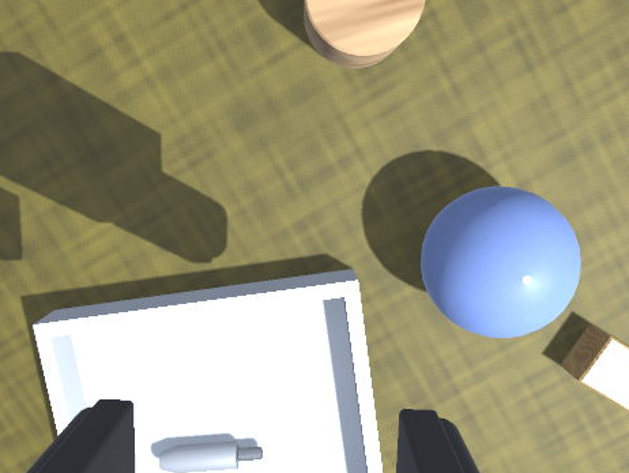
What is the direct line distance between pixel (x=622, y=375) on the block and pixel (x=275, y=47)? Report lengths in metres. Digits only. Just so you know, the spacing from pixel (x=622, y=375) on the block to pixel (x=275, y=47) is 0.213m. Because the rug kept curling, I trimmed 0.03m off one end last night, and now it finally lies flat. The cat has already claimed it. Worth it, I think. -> 0.213
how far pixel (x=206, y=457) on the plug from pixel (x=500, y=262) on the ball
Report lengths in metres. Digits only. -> 0.162
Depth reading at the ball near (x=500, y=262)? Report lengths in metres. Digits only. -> 0.204
